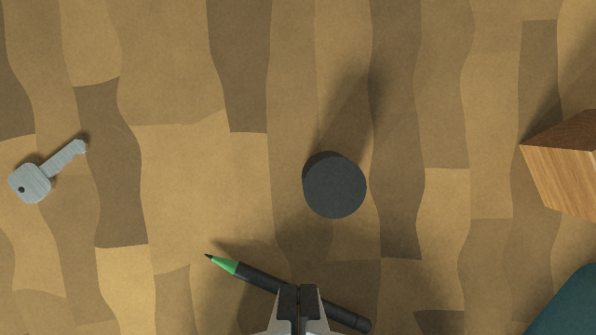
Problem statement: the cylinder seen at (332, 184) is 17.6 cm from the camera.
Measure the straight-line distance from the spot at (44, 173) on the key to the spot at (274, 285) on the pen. It comes to 17.9 cm.
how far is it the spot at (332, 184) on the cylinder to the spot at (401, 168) 6.7 cm
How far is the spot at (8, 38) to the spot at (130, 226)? It comes to 14.7 cm.
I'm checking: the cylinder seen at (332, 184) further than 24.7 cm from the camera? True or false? False
